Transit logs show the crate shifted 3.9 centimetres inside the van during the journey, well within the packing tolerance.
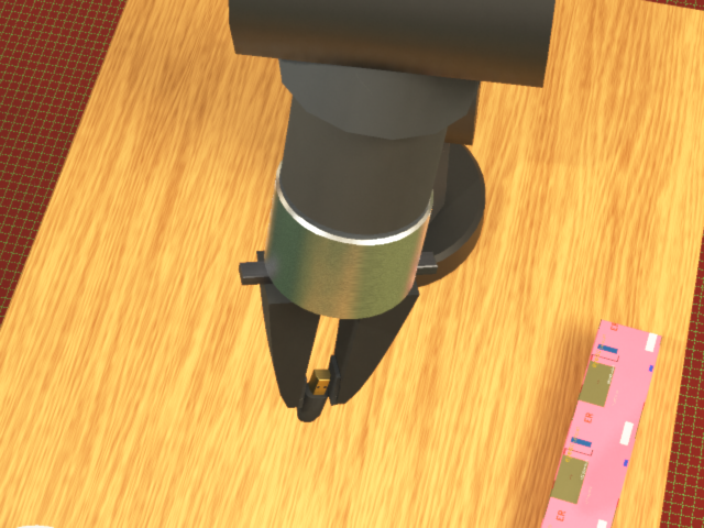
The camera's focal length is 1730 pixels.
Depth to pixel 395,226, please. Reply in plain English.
The camera is separated from pixel 395,226 by 74.6 centimetres.
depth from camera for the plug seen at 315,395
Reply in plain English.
The distance from the camera to the plug seen at 315,395 is 86.8 centimetres.
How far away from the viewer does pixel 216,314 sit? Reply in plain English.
The range from the camera to pixel 216,314 is 129.9 centimetres.
